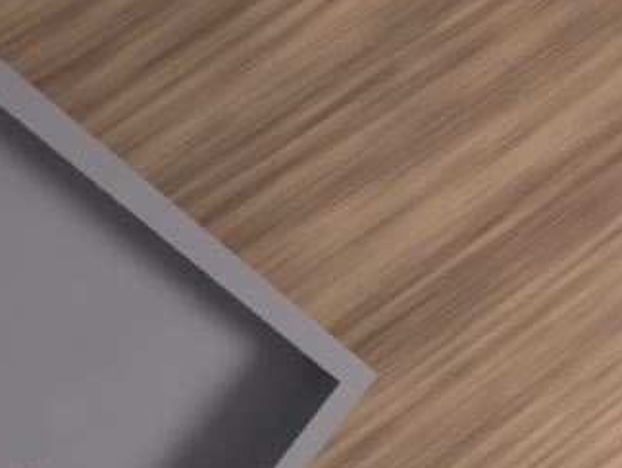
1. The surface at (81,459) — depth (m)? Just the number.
0.287
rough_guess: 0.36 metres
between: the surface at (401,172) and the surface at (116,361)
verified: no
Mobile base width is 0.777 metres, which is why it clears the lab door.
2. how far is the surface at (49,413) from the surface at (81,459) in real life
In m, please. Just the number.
0.015
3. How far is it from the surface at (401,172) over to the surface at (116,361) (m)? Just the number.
0.089
